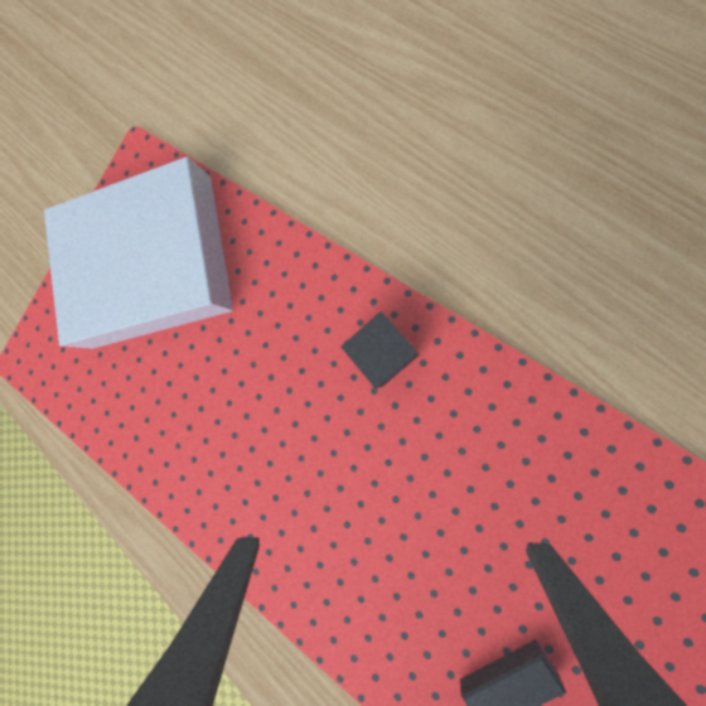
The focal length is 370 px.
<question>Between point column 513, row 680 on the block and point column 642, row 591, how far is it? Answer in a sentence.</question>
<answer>The vector from point column 513, row 680 on the block to point column 642, row 591 has a length of 3.4 in.</answer>
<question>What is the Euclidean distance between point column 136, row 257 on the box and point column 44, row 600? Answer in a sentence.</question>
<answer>Taking depth into account, point column 136, row 257 on the box and point column 44, row 600 are 71.5 in apart.</answer>
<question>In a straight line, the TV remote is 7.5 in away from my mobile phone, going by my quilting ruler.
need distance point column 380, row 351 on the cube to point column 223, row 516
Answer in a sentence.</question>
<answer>A string stretched from point column 380, row 351 on the cube to point column 223, row 516 would measure 6.5 in.</answer>
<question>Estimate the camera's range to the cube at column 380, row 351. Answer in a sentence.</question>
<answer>The distance between the lens and the cube at column 380, row 351 is 8.5 in.</answer>
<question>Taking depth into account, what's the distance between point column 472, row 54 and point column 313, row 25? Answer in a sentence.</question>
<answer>The segment joining point column 472, row 54 and point column 313, row 25 has a length of 4.7 in.</answer>
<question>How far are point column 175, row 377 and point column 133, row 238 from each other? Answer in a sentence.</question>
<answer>Measured in 3D, the distance from point column 175, row 377 to point column 133, row 238 is 4 in.</answer>
